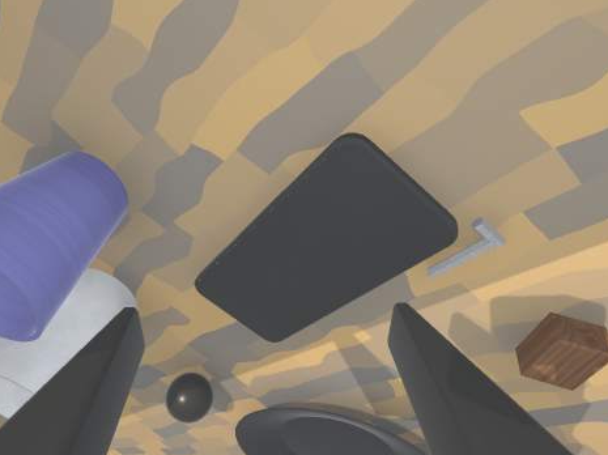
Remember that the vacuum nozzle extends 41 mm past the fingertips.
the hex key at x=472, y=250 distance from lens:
200 mm
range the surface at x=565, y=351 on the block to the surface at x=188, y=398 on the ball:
268 mm
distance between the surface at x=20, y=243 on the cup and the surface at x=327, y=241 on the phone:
146 mm
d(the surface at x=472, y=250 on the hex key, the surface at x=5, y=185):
233 mm
